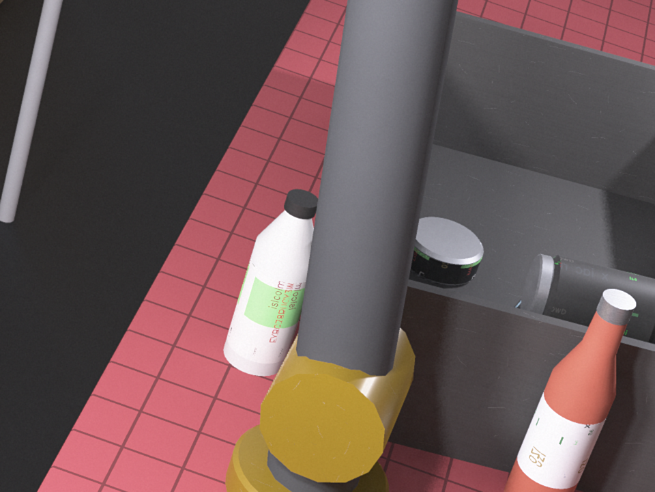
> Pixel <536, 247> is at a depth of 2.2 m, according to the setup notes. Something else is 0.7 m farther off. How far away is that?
2.9 m
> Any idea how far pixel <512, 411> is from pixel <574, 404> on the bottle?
0.09 m
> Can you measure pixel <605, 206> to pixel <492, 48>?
0.23 m
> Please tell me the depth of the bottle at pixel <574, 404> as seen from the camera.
1.74 m
